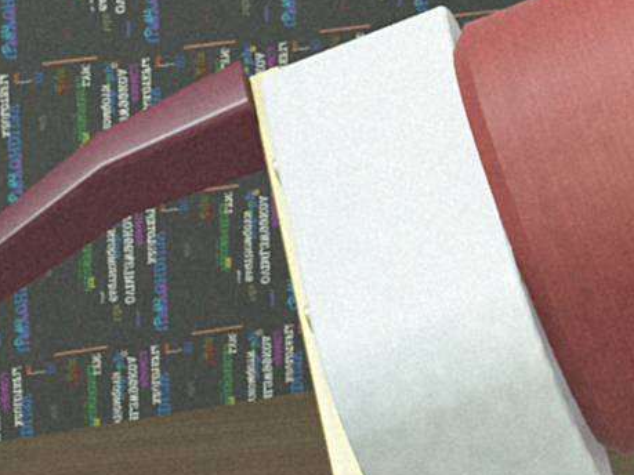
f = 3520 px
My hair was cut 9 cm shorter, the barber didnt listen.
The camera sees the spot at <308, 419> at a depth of 395.8 cm.
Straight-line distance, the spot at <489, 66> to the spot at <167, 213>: 339.9 cm.
